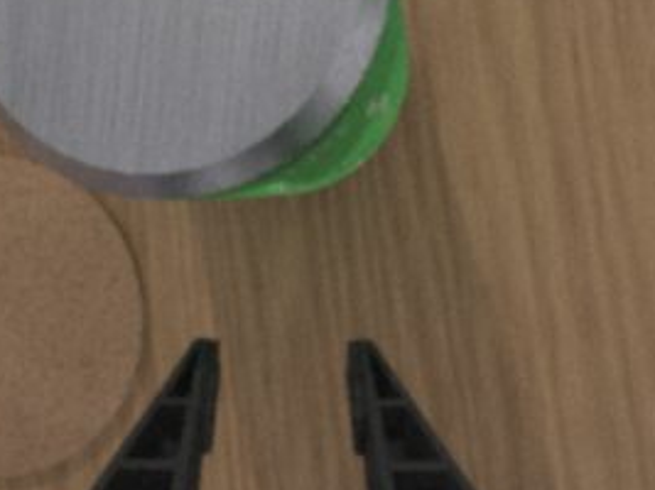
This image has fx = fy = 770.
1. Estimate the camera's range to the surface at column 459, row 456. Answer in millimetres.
225
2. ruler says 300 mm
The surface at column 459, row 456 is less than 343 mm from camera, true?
yes
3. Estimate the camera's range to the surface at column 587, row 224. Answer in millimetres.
288
